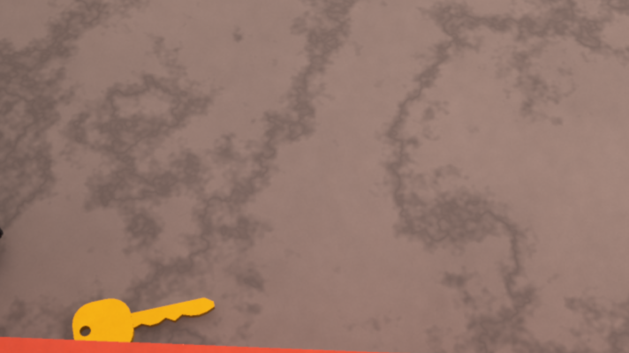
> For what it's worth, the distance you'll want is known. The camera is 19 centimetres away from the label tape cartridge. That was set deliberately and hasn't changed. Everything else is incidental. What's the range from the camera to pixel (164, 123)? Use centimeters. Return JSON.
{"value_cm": 41}
